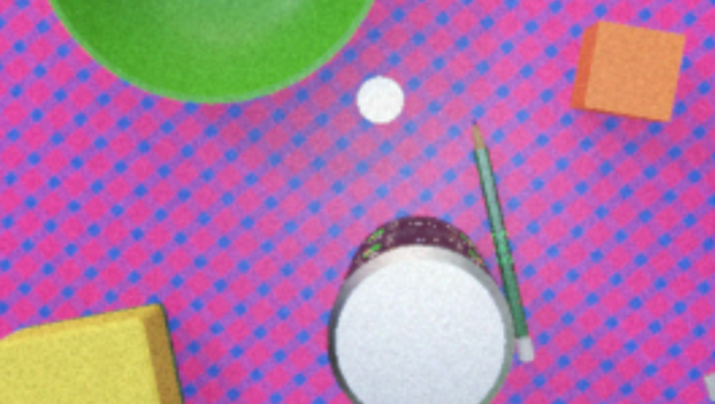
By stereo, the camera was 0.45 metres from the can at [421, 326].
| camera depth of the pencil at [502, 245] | 0.605 metres |
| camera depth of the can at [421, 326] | 0.45 metres |
